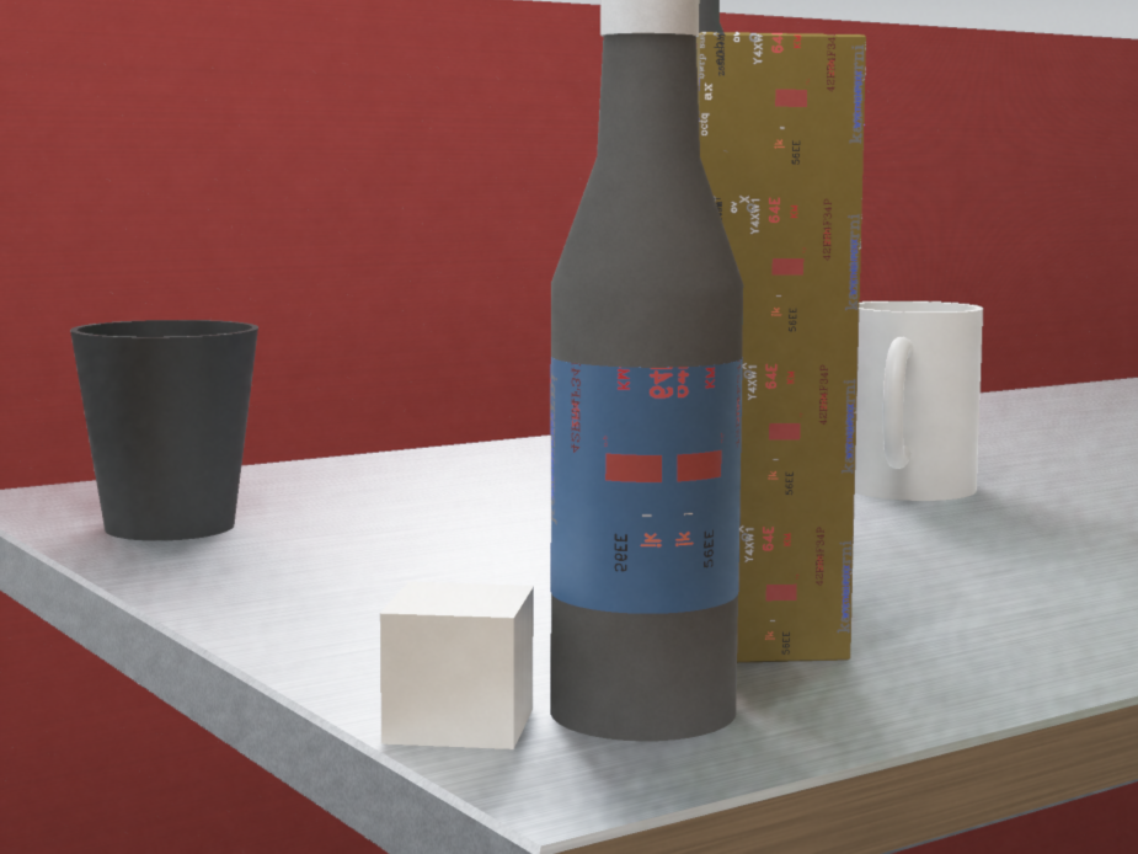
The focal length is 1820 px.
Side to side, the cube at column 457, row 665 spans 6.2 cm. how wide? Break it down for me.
True size ≈ 6.2 cm (your figure)
So the width is 6.2 cm.
